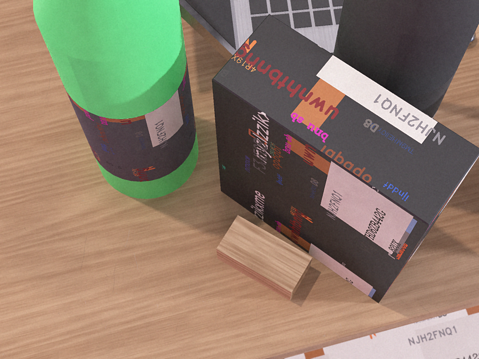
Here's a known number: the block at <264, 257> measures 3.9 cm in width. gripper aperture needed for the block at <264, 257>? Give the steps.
Actual size = 3.9 cm (as stated)
No estimate is needed, so the answer is 3.9 cm.
